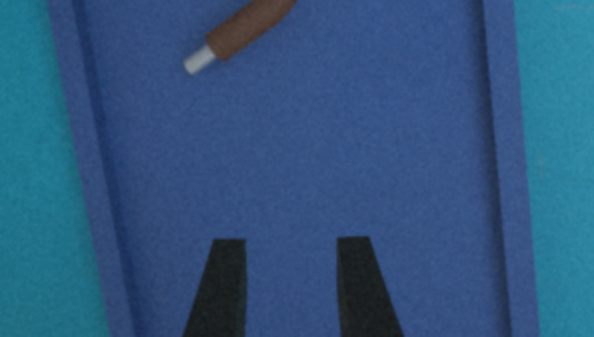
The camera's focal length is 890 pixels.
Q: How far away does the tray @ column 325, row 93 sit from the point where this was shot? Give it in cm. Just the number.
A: 26
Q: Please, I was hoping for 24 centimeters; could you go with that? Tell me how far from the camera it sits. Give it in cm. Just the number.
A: 26
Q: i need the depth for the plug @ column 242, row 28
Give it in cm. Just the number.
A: 24.8
